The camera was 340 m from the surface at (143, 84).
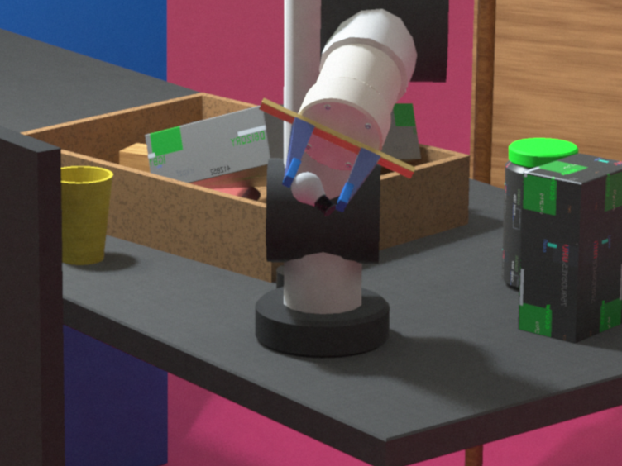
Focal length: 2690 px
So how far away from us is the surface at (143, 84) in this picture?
340 m can't be right. It looks like about 345 centimetres.
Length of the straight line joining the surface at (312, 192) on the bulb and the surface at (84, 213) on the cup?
Approx. 70 centimetres
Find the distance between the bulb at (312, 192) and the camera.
Approx. 200 centimetres
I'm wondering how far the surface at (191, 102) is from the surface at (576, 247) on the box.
Approx. 75 centimetres
